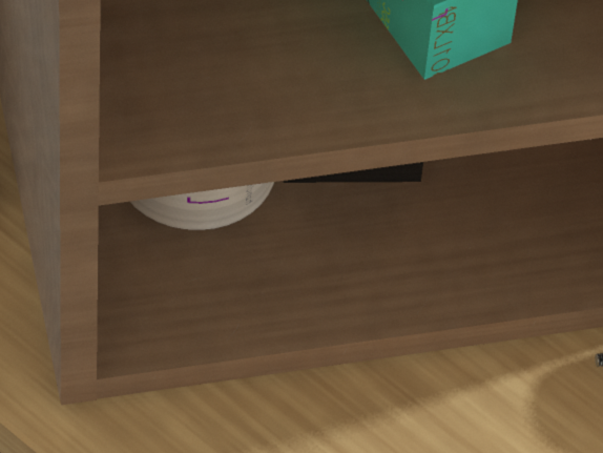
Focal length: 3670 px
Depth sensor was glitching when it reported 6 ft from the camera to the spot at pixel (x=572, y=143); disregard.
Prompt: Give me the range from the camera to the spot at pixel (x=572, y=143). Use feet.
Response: 5 ft

